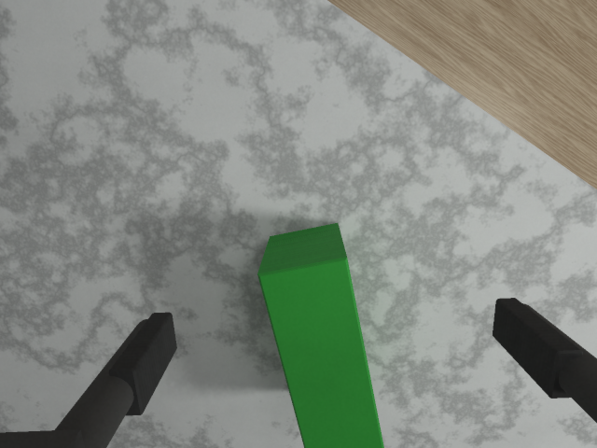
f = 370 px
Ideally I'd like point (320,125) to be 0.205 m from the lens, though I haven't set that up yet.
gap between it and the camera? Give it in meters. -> 0.242 m
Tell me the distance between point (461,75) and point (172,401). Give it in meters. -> 0.823 m
